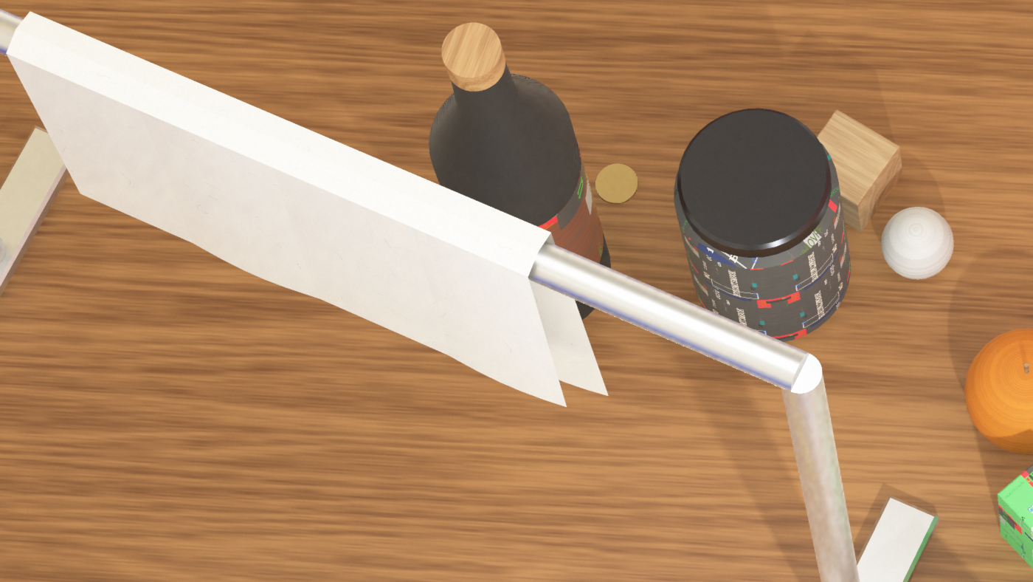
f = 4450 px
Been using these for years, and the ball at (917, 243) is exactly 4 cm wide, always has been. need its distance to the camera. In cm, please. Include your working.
Physical span = 4.0 cm, as given
Edge pixels: (881, 242), (953, 242)
Span in the image = 953 - 881 = 72 px
Depth = focal length * physical span / span in the image = 4450 * 4.0 / 72 = 247.2 cm
